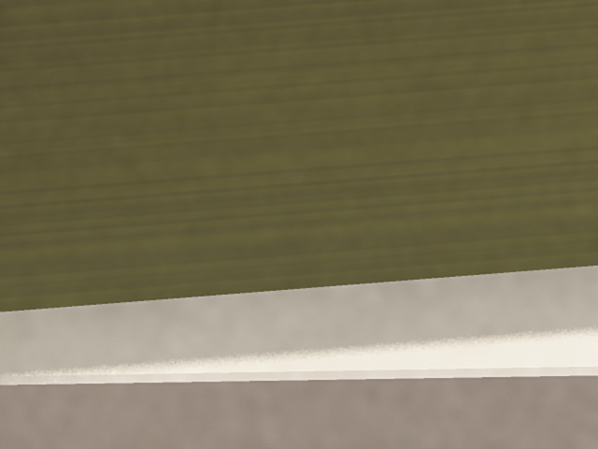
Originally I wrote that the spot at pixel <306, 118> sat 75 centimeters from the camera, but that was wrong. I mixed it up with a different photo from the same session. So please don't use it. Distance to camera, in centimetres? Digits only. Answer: 66.5
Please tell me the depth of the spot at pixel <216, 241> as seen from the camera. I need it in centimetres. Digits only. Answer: 67.9
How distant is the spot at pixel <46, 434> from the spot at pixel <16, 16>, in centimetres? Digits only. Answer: 13.1
